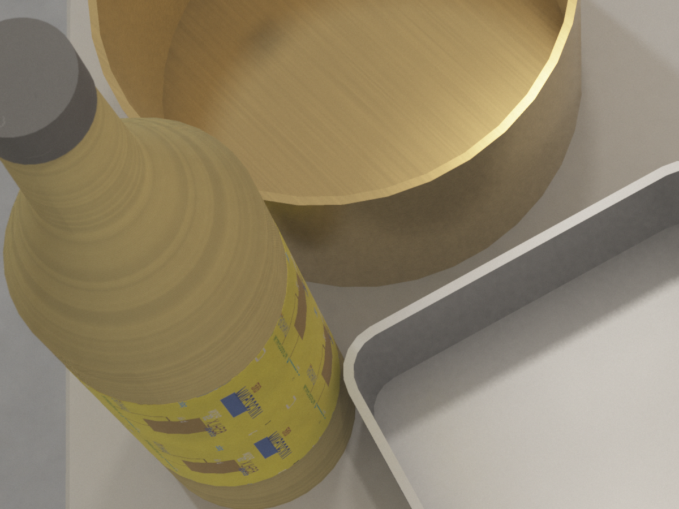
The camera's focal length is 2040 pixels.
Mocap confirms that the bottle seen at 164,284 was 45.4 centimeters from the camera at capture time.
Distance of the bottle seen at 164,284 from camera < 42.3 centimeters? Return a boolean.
False
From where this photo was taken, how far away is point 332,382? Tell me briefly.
Depth: 57.9 centimeters.
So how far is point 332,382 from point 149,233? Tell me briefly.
It comes to 14.6 centimeters.
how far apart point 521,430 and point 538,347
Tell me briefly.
I get 2.6 centimeters.
